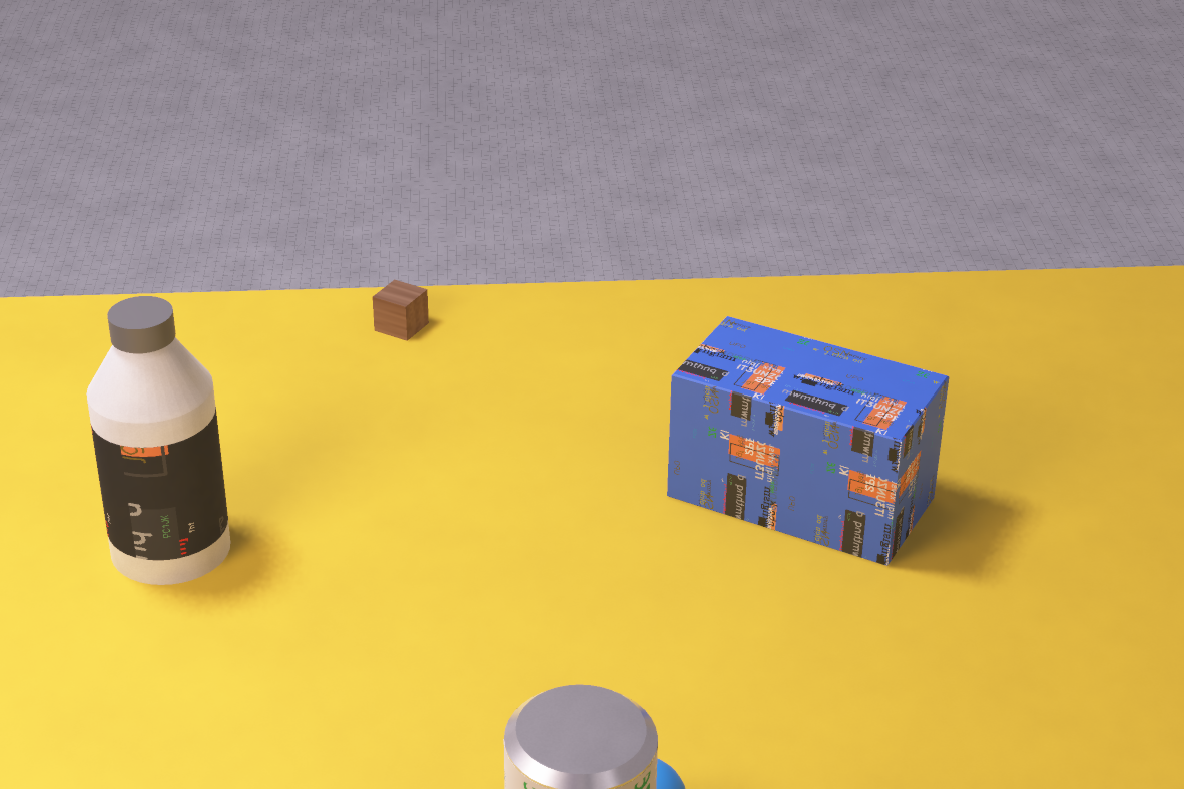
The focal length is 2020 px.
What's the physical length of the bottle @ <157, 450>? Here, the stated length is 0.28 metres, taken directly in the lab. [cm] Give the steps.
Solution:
Real size = 28.0 cm (from the question)
Answer: 28.0 cm
